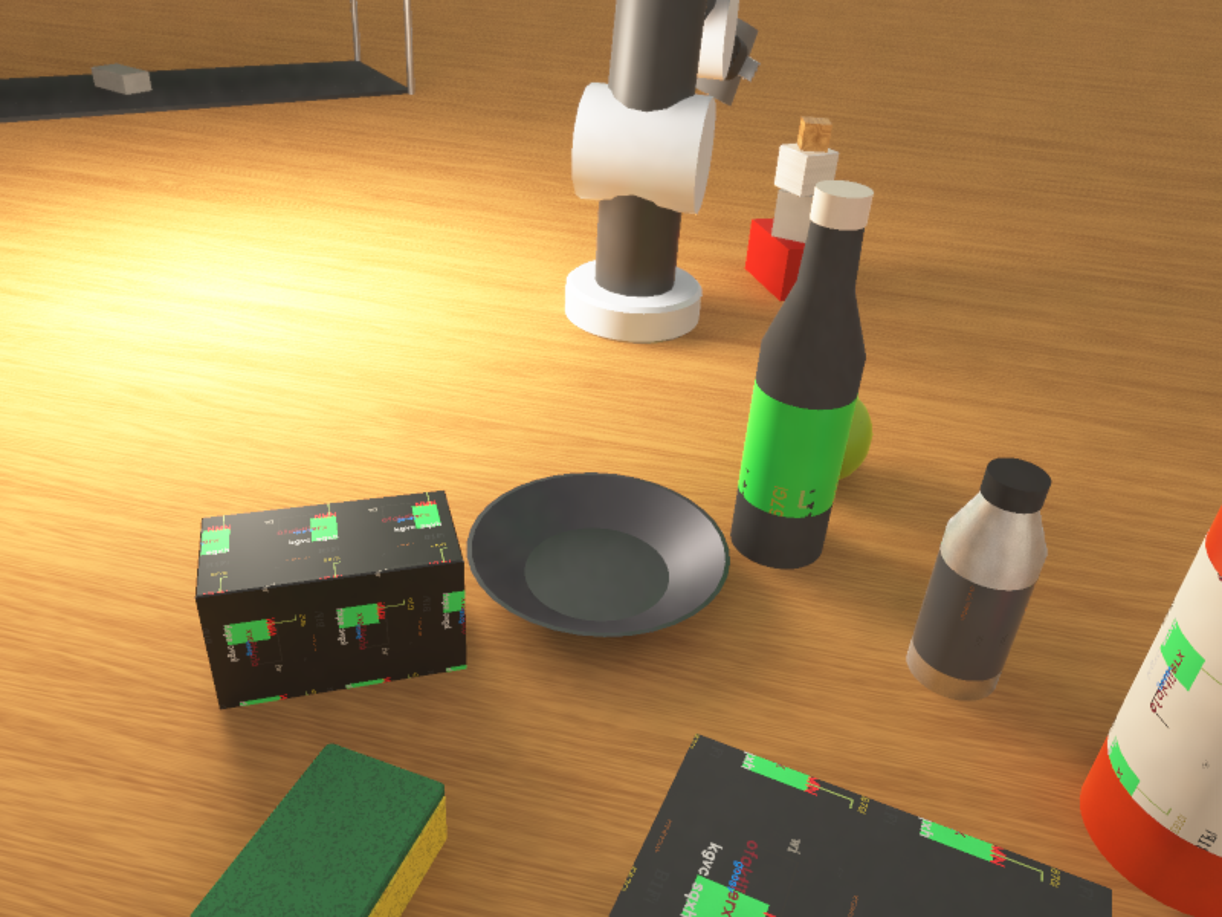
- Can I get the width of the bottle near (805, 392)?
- 57 millimeters
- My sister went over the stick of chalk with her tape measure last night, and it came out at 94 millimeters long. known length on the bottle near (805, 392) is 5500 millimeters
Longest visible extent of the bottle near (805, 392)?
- It looks closer to 234 millimeters, so I'd double-check that 5500 millimeters.
